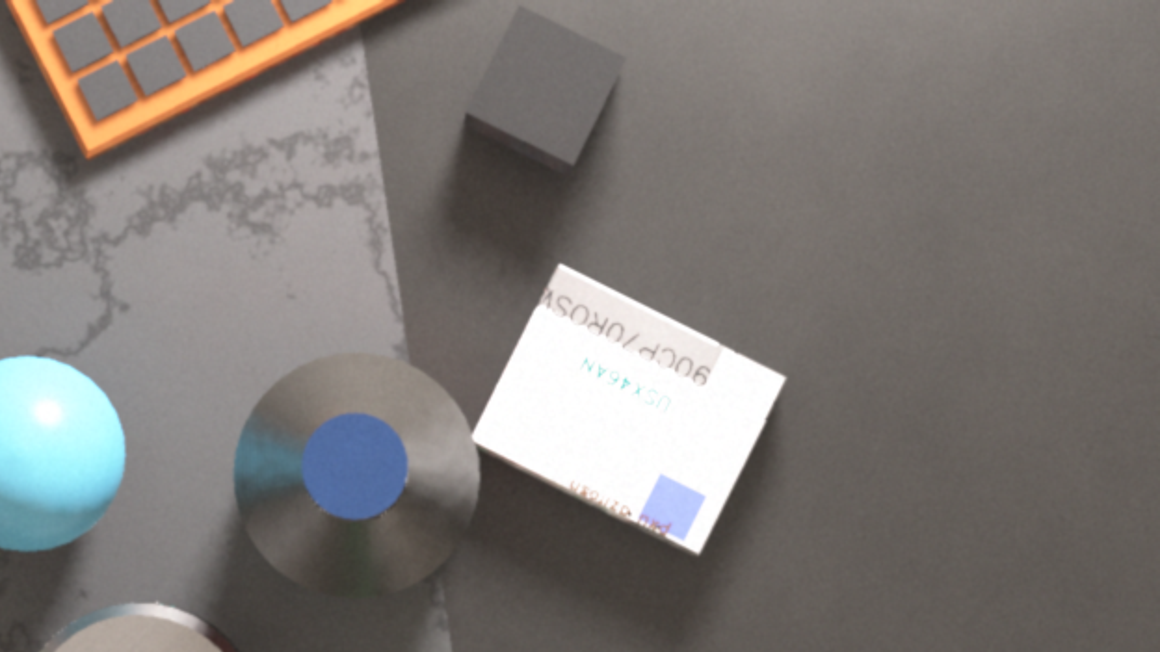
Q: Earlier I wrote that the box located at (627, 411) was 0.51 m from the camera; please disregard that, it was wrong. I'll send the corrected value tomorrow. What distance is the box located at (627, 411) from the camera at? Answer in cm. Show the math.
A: Physical size ≈ 8.7 cm
Endpoints: (514, 353), (740, 466)
Size in pixels = √((740 − 514)² + (466 − 353)²) = 253 px
Focal length ≈ 4380 px
Depth = focal length × physical size ÷ size in pixels = 4380 × 8.7 ÷ 253 = 150.6 cm
